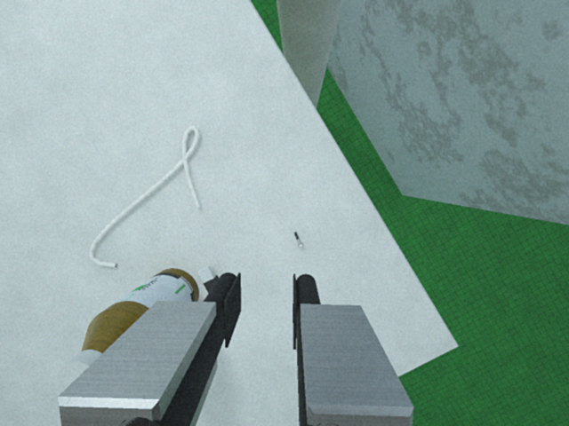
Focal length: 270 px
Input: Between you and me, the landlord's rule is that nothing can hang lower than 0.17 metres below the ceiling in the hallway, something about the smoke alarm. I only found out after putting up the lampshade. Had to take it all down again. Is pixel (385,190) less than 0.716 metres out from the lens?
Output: no
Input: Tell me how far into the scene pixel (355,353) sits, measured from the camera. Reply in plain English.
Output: 0.064 metres from the camera.
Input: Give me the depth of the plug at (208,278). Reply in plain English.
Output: Estimated at 0.317 metres.
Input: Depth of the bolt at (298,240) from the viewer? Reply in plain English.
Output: The bolt at (298,240) sits about 0.313 metres away.
